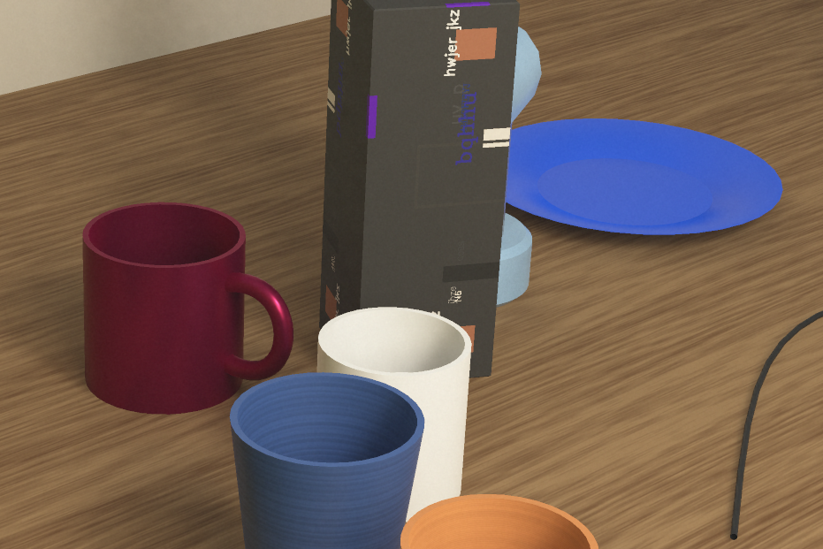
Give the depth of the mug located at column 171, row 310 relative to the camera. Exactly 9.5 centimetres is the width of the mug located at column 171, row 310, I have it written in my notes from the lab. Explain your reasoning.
True span = 9.5 cm, as given
Endpoints: (84, 309), (287, 306)
Apparent span = sqrt((287 - 84)^2 + (309 - 306)^2) = 203 px
Focal length: about 2080 px
Depth = focal length * true span / apparent span = 2080 * 9.5 / 203 = 97.3 cm
